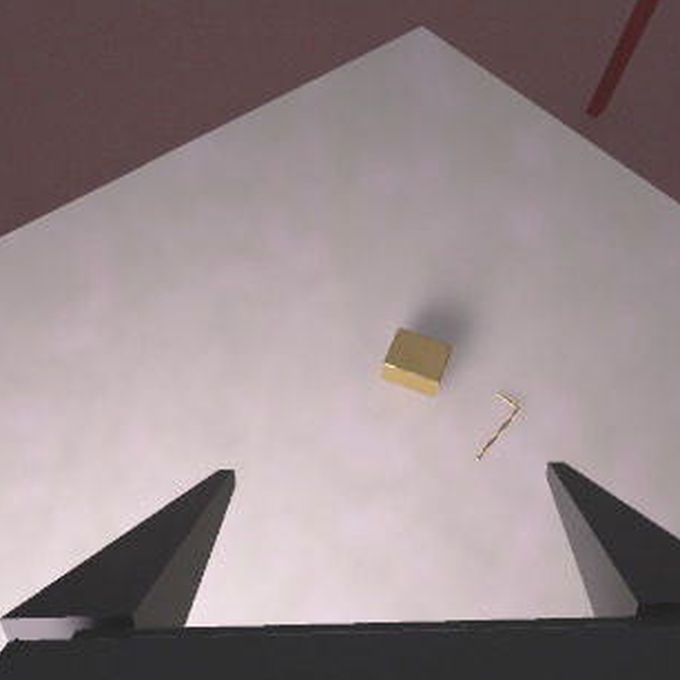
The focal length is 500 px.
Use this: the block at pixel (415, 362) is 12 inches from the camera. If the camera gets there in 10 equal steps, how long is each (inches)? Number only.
1.2
